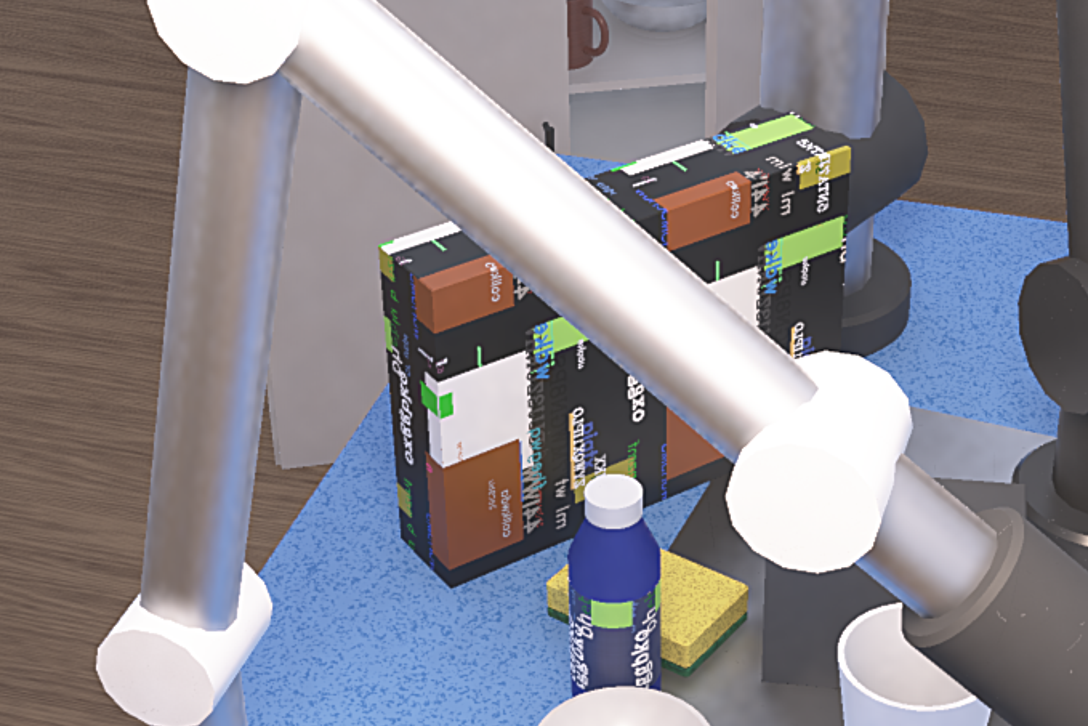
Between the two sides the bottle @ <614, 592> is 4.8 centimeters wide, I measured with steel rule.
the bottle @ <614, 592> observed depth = 119.9 centimeters
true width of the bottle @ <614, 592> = 4.8 centimeters
